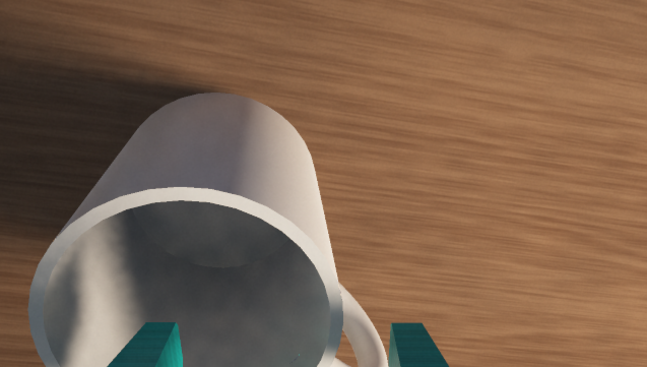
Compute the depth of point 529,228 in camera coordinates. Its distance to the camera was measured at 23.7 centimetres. 23.7 centimetres
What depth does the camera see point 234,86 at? 19.9 centimetres
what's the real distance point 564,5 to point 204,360 18.3 centimetres
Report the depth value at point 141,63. 19.2 centimetres
